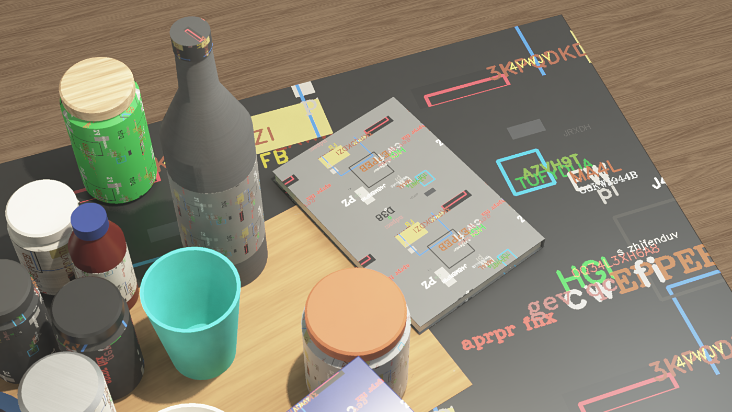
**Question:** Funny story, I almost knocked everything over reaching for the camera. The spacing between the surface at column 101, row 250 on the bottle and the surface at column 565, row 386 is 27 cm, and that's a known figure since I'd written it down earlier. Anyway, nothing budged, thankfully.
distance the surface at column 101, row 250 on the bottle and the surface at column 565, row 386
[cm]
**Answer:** Measured point to point, the surface at column 101, row 250 on the bottle and the surface at column 565, row 386 are 27 cm apart.

